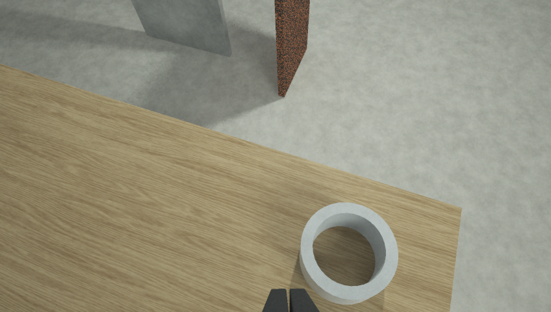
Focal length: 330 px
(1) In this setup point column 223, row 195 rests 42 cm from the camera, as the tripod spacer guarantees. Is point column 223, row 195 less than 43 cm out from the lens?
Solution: yes
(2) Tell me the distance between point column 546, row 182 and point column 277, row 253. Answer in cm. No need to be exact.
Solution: ~149 cm
